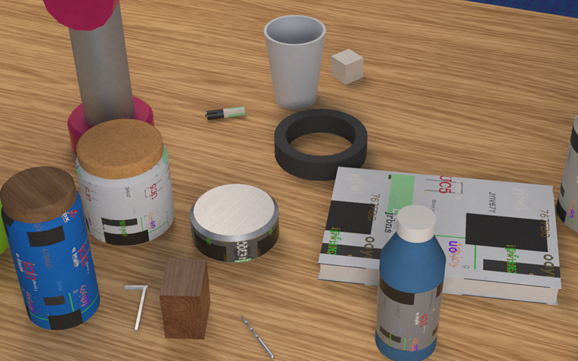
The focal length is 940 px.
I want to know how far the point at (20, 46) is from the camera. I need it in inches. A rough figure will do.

48 inches

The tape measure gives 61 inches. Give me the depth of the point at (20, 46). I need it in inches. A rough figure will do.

61 inches

